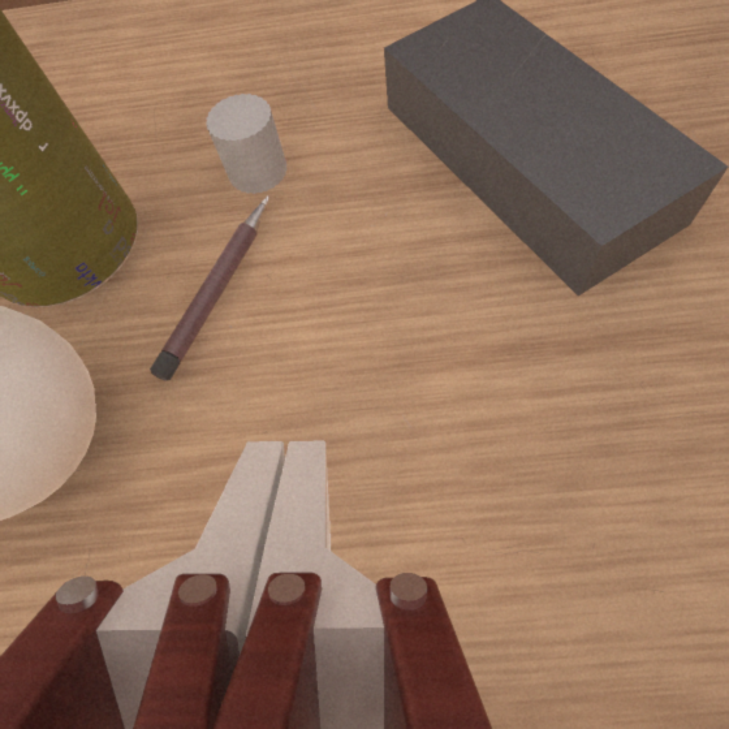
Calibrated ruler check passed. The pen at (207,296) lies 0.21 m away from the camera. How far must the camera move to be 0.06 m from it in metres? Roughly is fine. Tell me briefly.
It works out to 0.15 m.
